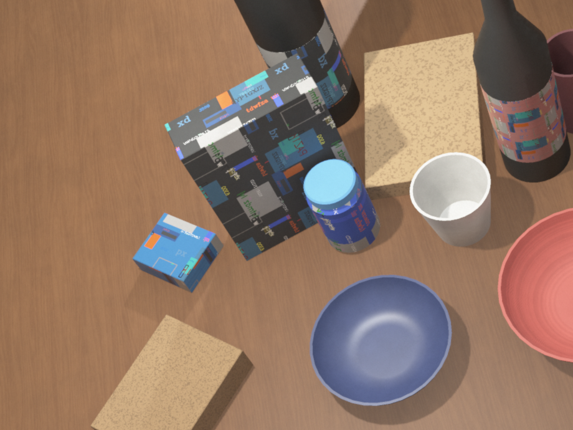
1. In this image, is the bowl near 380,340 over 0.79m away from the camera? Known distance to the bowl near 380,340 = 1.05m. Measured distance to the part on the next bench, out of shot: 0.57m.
yes
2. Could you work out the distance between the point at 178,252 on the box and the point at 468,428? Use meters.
approx. 0.32m
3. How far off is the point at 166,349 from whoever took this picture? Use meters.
approx. 1.08m
